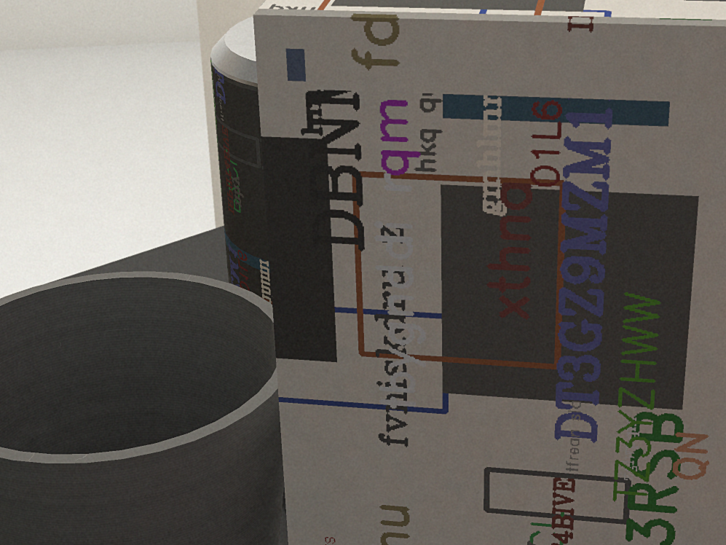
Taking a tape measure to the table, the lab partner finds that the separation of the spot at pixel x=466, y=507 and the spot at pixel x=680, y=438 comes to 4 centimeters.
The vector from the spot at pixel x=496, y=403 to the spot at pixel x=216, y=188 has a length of 209 centimeters.
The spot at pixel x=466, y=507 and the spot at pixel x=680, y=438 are 4 centimeters apart.
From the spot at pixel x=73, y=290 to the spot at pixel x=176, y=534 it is 7 centimeters.
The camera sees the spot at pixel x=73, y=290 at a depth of 32 centimeters.
